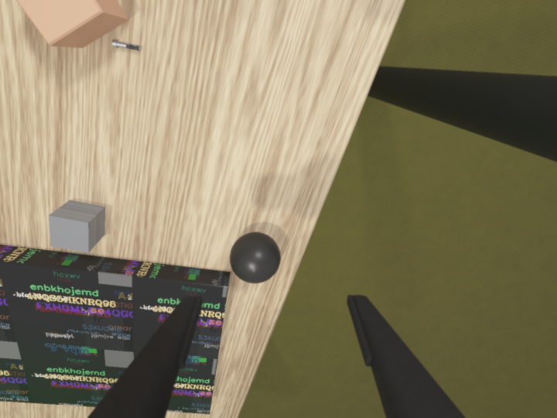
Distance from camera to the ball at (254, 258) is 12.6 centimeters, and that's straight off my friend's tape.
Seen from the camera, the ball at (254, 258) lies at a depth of 12.6 centimeters.
